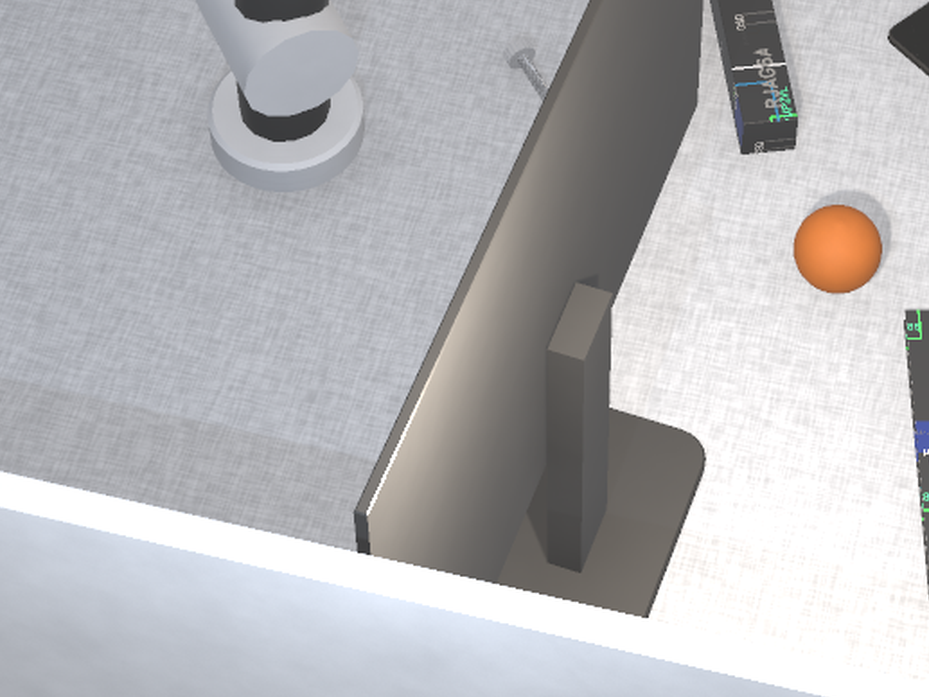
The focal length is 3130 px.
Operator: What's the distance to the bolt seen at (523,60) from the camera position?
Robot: Roughly 248 cm.
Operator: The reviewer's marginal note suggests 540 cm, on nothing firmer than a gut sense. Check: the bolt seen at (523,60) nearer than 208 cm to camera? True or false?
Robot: False.
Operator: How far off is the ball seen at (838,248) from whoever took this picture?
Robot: Somewhere near 232 cm.
